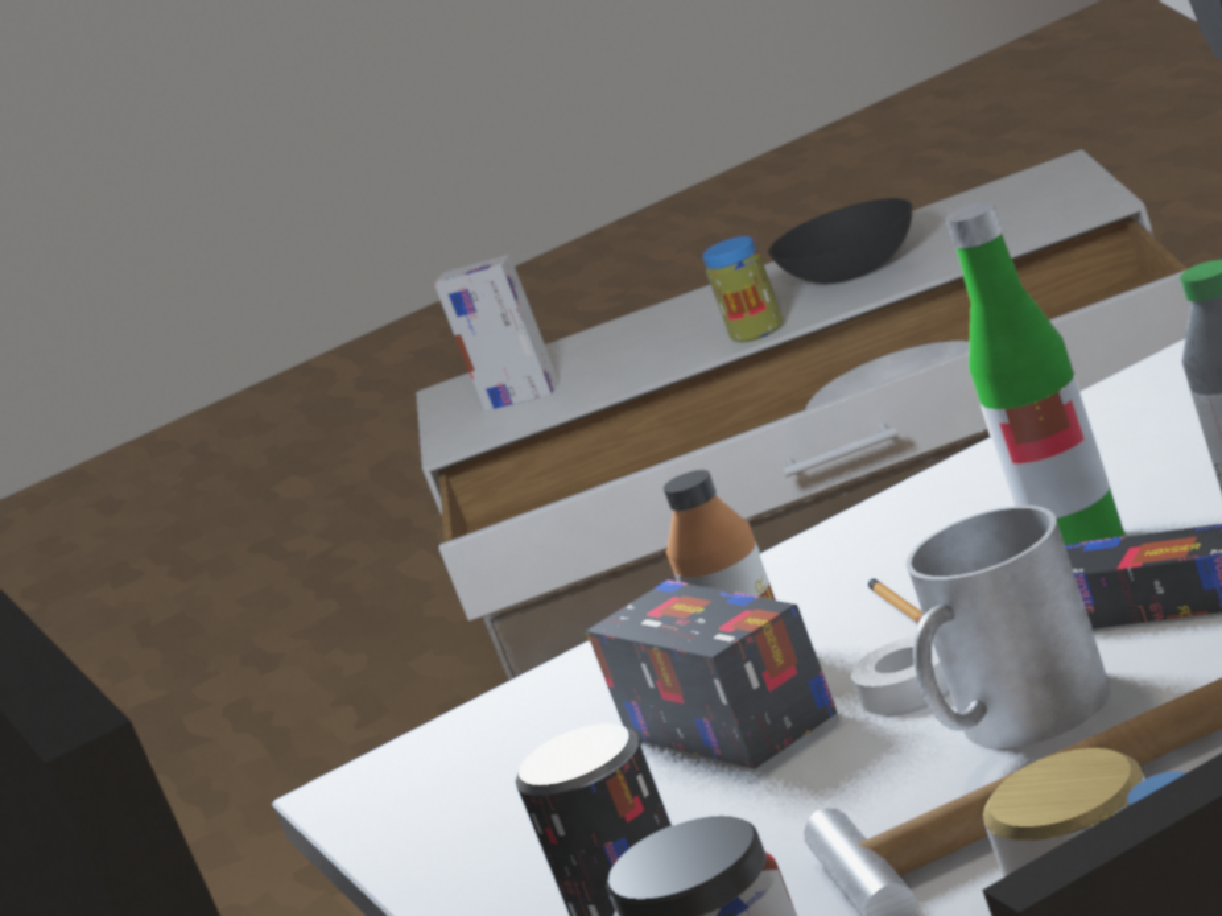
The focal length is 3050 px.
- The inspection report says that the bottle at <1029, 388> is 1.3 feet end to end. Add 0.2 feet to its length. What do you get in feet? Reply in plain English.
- Going by the figure you gave, it's 1.5 feet.
